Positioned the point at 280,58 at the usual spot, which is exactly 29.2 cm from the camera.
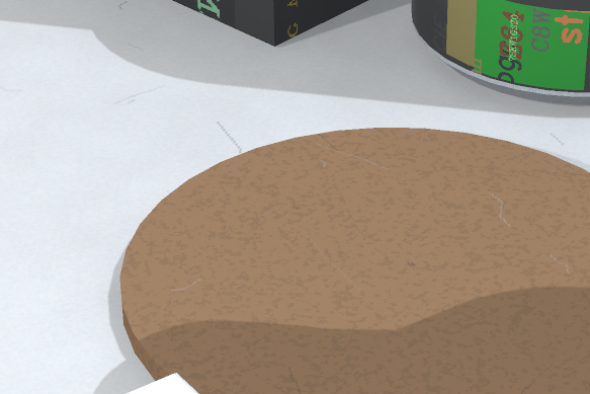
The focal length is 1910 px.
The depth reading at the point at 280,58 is 29.2 cm.
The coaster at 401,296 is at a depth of 23.3 cm.
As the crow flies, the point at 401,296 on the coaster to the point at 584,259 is 2.5 cm.
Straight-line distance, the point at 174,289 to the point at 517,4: 6.8 cm.
